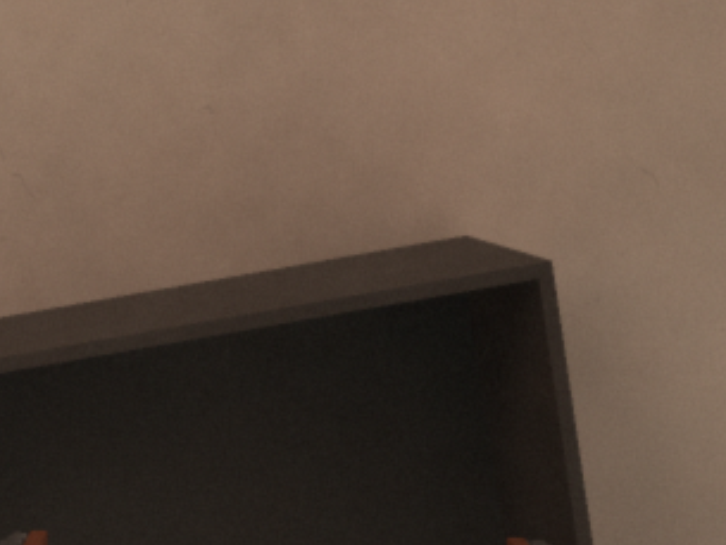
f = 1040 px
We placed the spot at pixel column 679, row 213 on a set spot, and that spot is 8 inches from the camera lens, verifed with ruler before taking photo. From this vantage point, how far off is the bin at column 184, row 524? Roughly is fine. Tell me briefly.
That's 8 inches.
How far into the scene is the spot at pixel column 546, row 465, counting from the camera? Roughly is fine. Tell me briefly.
The camera is 6 inches from the spot at pixel column 546, row 465.
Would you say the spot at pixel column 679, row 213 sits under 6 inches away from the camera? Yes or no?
No.
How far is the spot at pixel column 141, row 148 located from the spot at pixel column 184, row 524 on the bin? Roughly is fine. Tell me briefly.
I get 3 inches.
